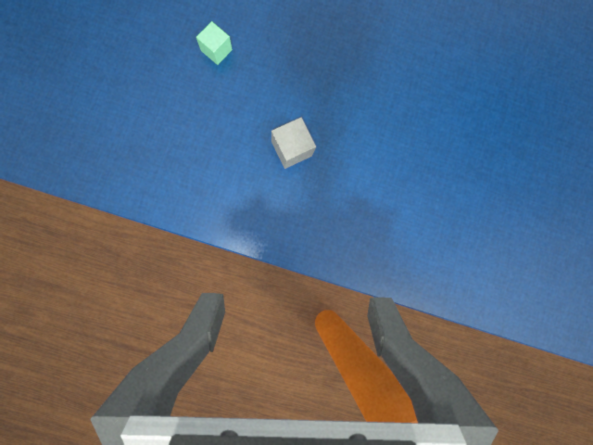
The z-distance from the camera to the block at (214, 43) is 16 inches.
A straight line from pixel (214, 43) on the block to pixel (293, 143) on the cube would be 6.7 inches long.
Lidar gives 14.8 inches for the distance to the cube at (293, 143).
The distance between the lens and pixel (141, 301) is 39.2 inches.
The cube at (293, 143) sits 14.8 inches from the camera.
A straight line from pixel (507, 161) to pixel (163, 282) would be 38.1 inches long.
